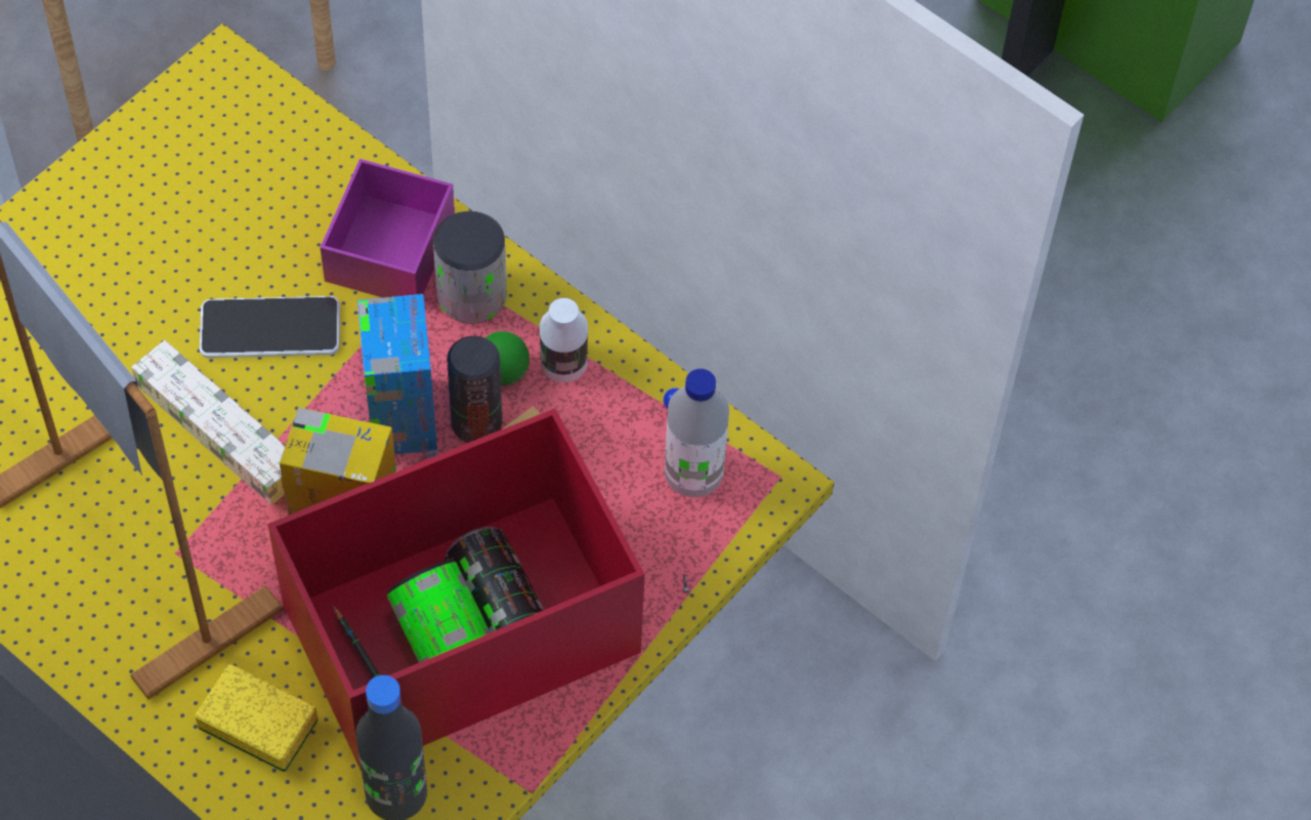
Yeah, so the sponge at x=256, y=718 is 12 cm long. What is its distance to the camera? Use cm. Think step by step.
Real size = 12.0 cm (your figure)
Edges: (209, 693), (304, 741)
Size in pixels = sqrt((304 - 209)^2 + (741 - 693)^2) = 106 px
Focal length: about 2860 px
Depth = focal length * real size / size in pixels = 2860 * 12.0 / 106 = 323.8 cm
